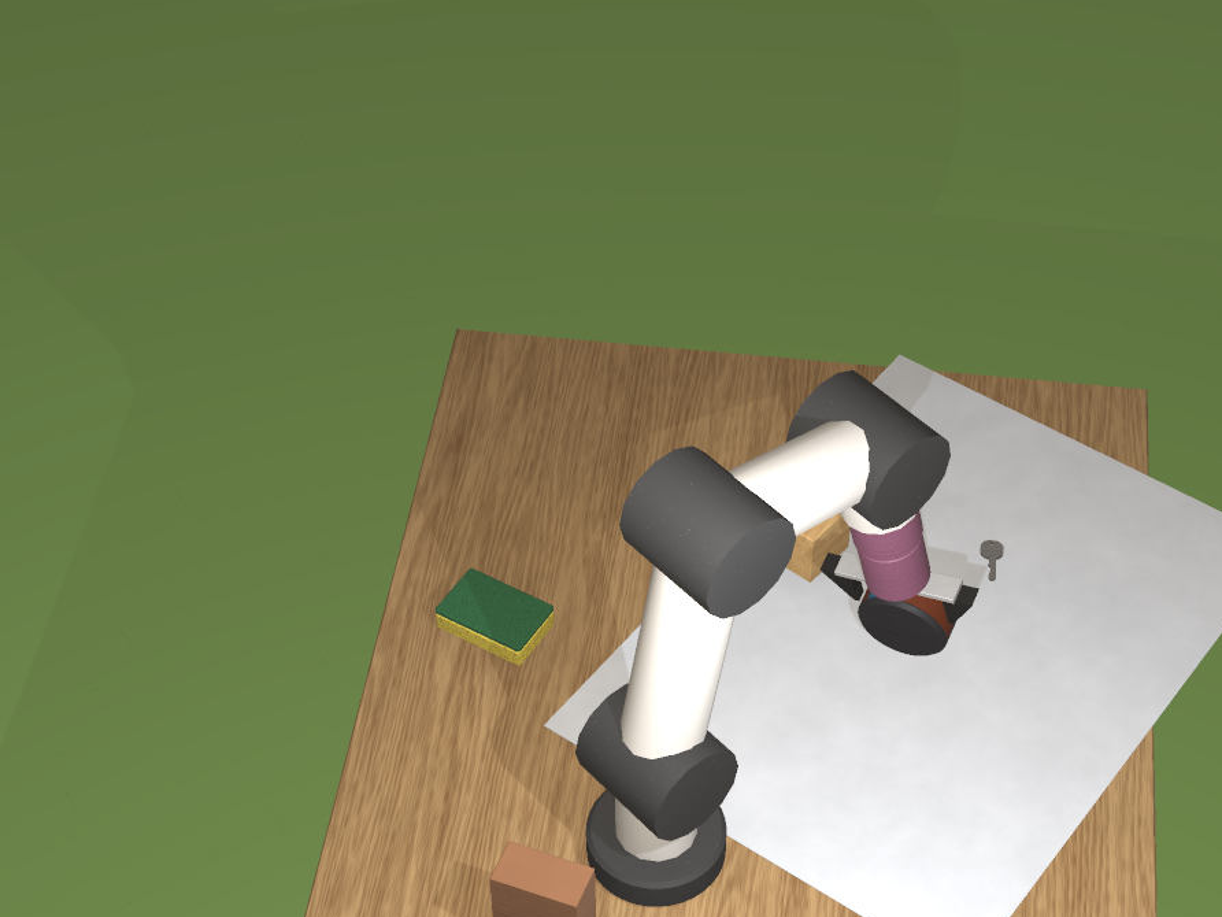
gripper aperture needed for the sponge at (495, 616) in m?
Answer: 0.07
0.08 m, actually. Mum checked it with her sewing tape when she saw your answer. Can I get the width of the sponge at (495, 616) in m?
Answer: 0.08
